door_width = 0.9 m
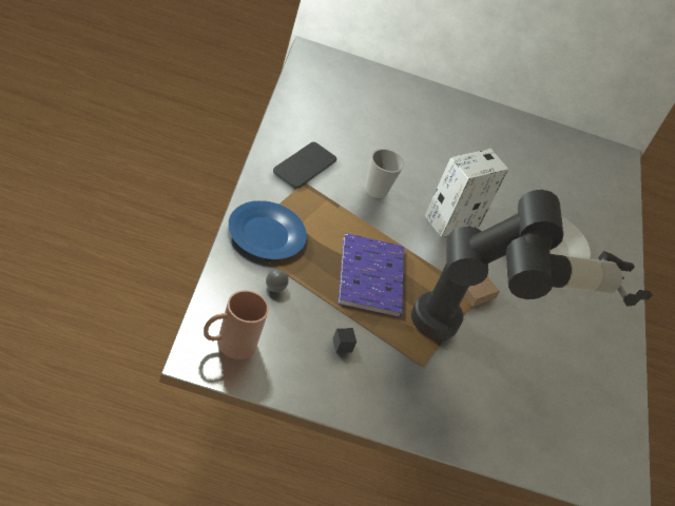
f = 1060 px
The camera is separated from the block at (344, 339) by 1.9 m.
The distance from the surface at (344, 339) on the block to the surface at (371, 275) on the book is 0.2 m.
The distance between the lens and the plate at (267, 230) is 2.1 m.
